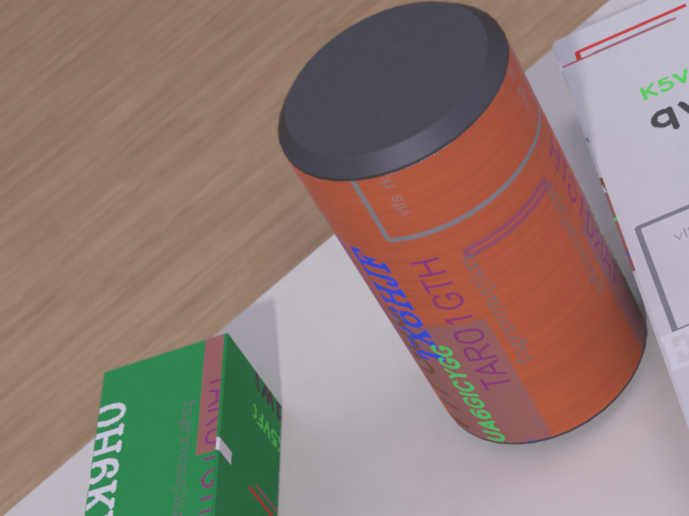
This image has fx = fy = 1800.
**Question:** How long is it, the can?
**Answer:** Probably 13.3 cm.

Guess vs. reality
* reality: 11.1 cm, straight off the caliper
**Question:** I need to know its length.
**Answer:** You said it's 11.1 cm.

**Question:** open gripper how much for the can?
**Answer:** 5.4 cm wide.

